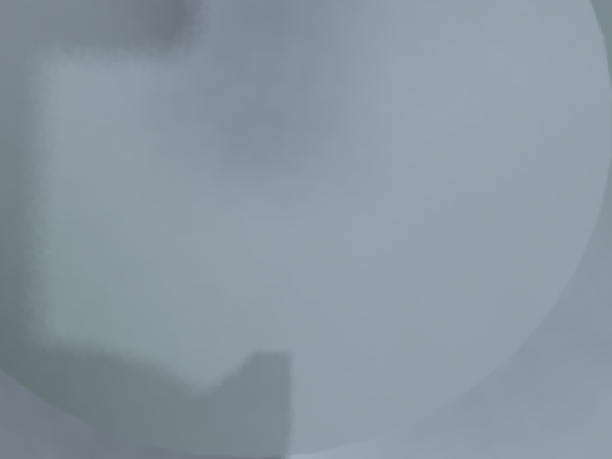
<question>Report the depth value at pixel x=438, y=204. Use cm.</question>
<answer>21.1</answer>
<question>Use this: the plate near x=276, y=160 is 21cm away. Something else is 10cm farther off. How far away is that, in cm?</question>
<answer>31</answer>
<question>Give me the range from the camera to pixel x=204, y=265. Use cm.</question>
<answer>22</answer>
